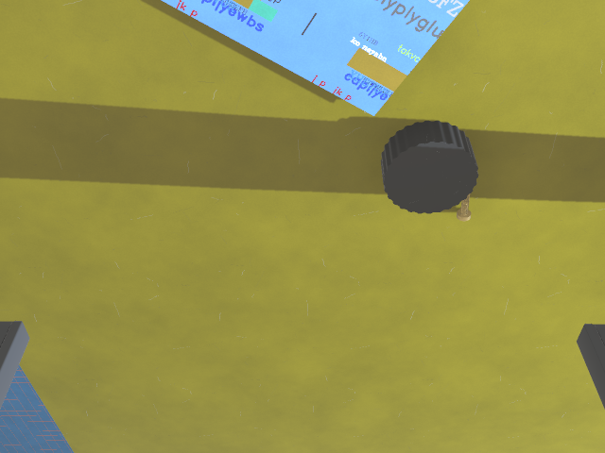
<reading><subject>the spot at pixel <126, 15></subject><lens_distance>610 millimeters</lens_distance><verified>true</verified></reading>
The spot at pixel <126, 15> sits 610 millimeters from the camera.
